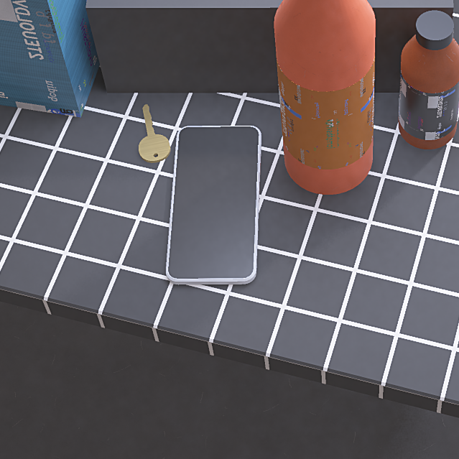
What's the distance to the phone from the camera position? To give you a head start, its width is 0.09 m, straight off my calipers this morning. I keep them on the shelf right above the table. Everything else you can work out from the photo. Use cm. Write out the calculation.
True span ≈ 9.0 cm (your figure)
Endpoints: (171, 203), (259, 206)
Span in the image = √((259 - 171)² + (206 - 203)²) = 88 px
Focal length ≈ 1380 px
Depth = focal length · true span / span in the image = 1380 · 9.0 / 88 = 141.1 cm
